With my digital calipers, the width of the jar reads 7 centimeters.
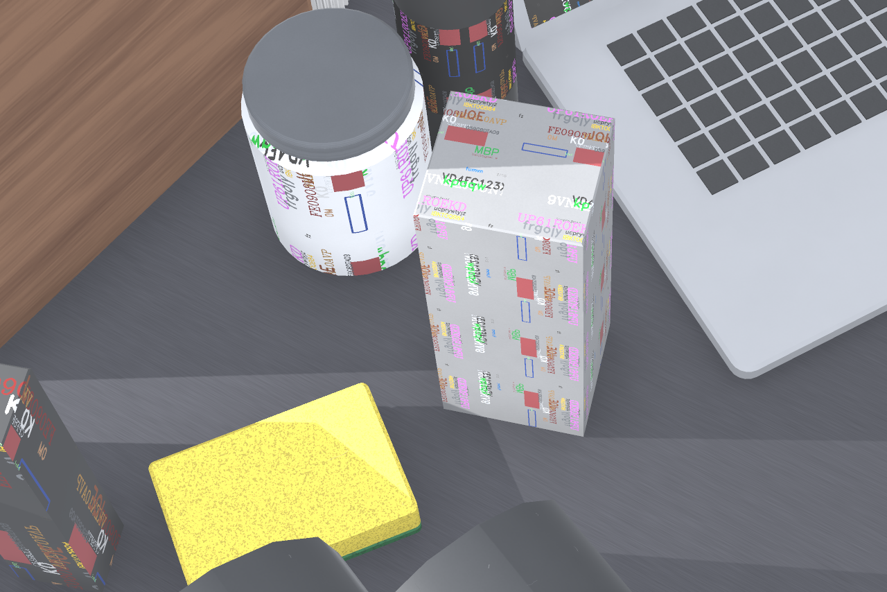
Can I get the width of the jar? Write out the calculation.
True size ≈ 7.0 cm, as given
There's nothing to calculate: the width is 7.0 cm.
